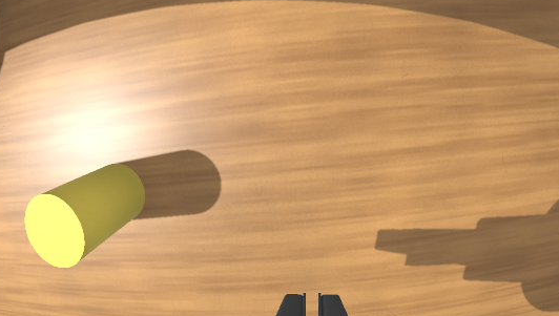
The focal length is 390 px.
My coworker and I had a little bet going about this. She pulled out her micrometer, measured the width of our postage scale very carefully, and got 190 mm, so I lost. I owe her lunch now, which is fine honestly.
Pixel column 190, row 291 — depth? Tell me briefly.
I'd estimate 182 mm.
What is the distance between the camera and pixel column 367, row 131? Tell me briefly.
Its depth is about 160 mm.
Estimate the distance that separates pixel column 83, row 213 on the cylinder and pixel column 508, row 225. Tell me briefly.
I get 179 mm.
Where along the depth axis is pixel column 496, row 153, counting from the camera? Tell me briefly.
It's about 157 mm away.
